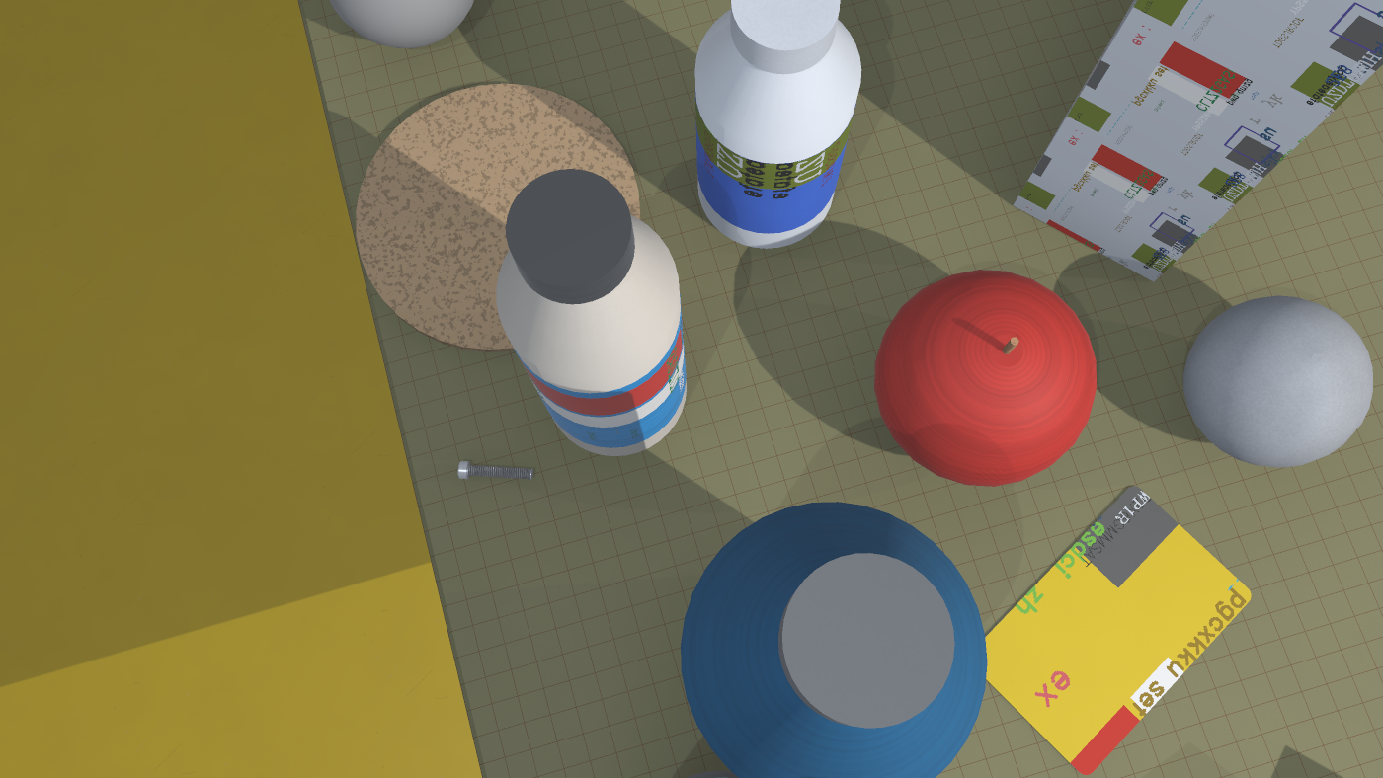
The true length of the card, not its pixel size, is 8.5 centimetres.
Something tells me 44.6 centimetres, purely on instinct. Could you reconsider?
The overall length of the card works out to 8.5 centimetres.
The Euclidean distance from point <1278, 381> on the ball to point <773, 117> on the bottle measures 17.7 centimetres.
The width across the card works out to 5.4 centimetres.
